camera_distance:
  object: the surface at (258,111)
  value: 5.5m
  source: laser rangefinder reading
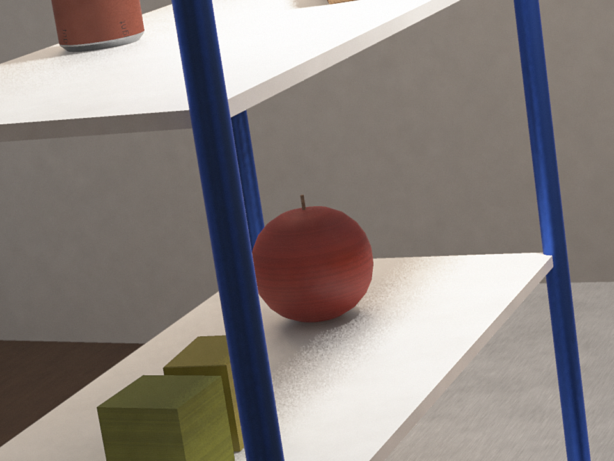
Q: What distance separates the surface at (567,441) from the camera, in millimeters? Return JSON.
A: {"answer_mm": 1564}
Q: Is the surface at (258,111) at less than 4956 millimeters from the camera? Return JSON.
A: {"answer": false}
